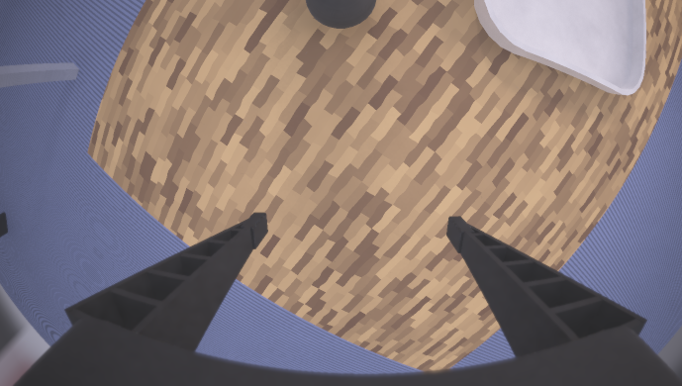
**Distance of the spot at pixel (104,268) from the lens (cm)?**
around 115cm

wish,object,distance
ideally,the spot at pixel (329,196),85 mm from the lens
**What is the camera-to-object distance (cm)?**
around 27.4cm

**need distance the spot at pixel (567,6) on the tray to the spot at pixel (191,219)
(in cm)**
around 47.9cm

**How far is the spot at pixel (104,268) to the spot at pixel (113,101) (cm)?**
around 146.8cm

